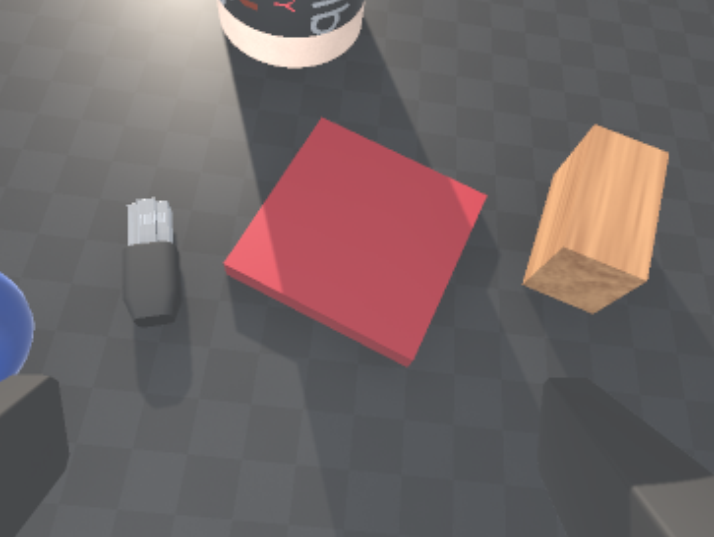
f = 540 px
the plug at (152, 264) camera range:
155 mm
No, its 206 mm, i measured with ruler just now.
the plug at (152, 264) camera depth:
206 mm
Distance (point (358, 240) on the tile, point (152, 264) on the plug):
81 mm
